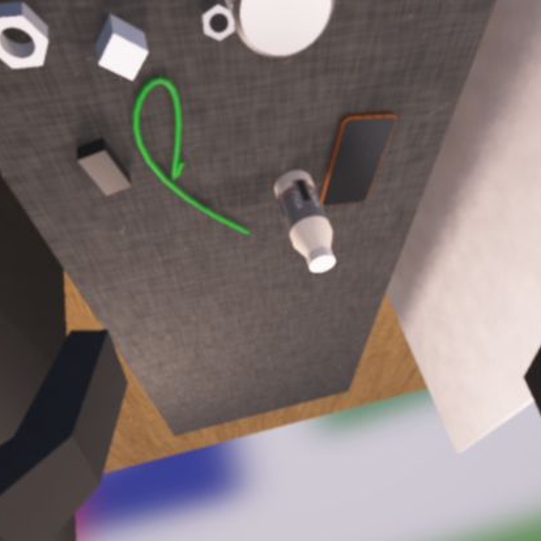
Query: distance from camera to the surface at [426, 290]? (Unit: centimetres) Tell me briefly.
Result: I'd estimate 128.1 centimetres.
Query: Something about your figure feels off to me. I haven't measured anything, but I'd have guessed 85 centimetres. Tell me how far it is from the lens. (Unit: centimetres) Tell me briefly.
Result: Depth: 128.1 centimetres.
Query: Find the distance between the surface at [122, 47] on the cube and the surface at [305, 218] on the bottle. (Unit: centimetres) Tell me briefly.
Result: Close to 25.1 centimetres.
